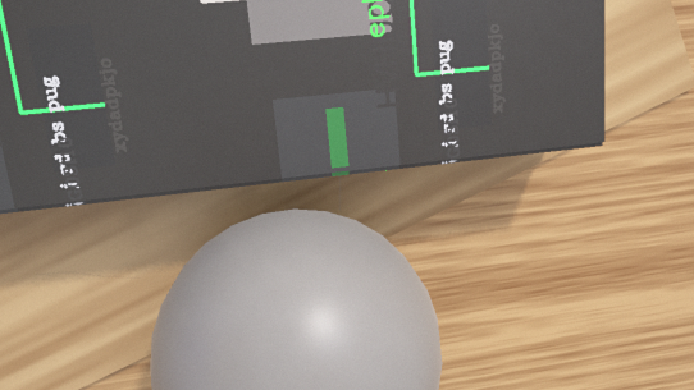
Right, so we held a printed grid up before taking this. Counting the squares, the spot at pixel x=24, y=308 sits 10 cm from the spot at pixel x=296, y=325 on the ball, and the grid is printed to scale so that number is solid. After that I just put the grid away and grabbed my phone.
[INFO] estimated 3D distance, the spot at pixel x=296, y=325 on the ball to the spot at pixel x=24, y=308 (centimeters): 10
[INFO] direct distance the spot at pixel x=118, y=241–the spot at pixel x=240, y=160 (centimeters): 5
